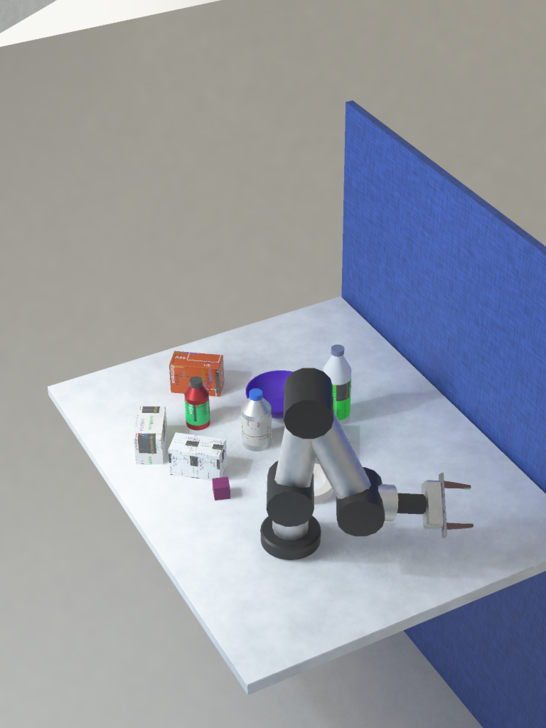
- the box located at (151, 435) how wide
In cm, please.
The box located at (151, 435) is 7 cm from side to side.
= 7
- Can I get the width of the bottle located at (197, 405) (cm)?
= 5
